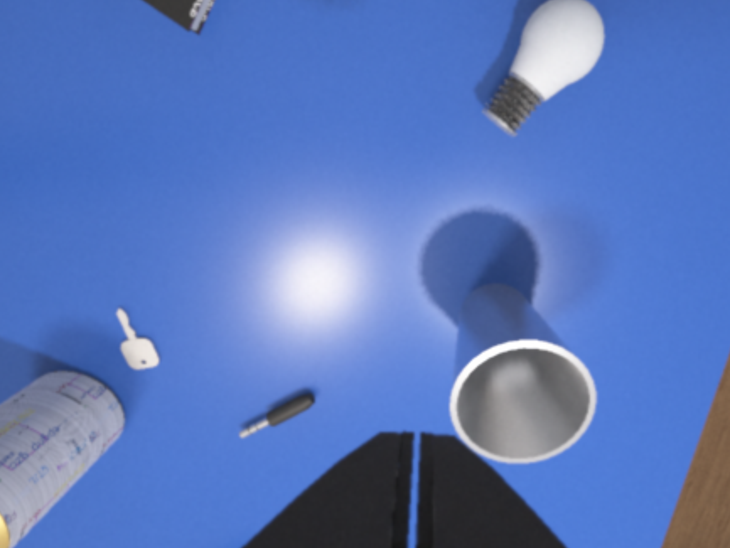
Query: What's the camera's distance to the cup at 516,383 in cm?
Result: Roughly 27.7 centimetres.
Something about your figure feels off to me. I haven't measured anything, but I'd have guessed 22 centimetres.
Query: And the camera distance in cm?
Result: The camera is 27.7 centimetres from the cup at 516,383.
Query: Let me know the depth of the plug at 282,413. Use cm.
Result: Close to 35.2 centimetres.
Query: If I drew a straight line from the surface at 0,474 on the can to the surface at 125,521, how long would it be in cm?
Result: It comes to 17.2 centimetres.
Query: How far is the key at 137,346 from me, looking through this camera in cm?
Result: 35.8 centimetres.
